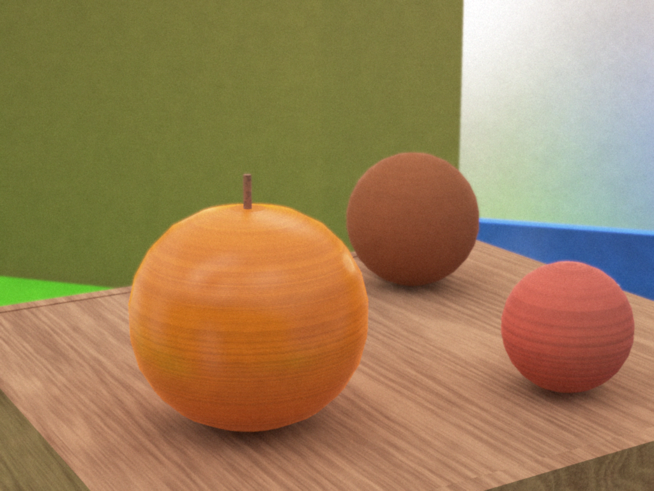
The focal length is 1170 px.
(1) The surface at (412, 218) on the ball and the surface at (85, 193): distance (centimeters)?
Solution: about 432.4 centimeters
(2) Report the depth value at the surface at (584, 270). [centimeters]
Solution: about 37.3 centimeters
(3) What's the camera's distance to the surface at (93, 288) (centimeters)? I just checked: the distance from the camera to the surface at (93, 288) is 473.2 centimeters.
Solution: 473.2 centimeters
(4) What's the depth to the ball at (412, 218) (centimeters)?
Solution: about 47.2 centimeters
